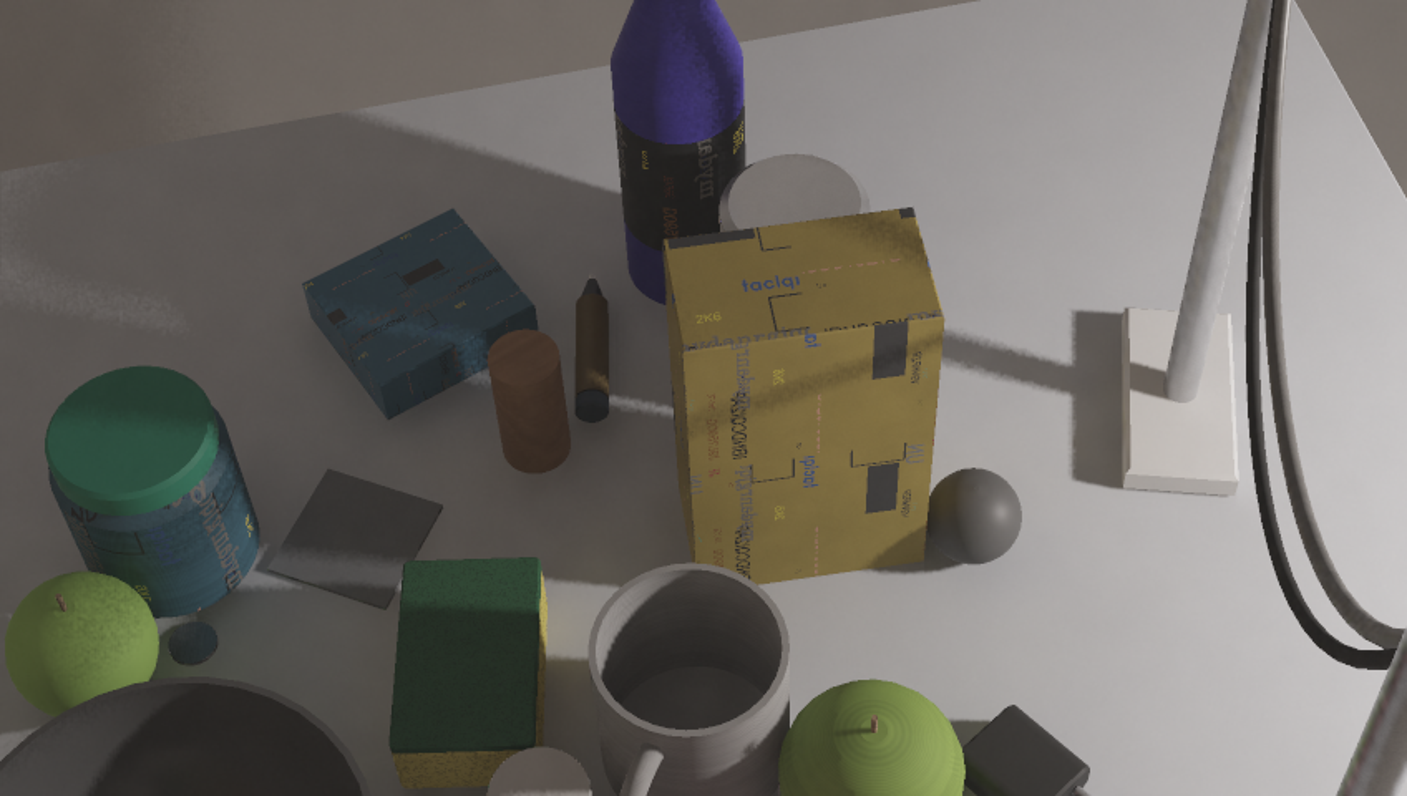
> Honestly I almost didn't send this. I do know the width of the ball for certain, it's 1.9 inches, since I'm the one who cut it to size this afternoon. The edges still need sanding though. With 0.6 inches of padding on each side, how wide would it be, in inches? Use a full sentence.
That comes to 3.1 inches.
